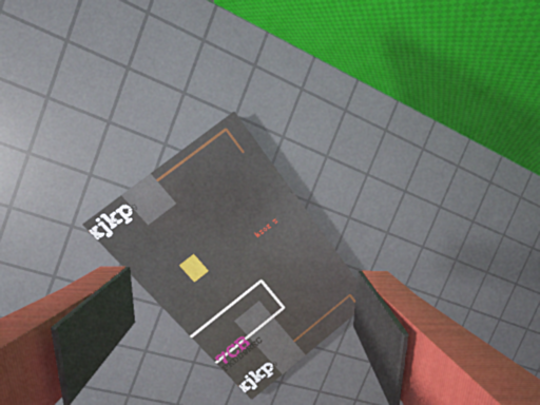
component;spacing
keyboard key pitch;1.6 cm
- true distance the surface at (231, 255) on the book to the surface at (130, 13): 18.9 cm
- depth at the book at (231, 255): 21.2 cm
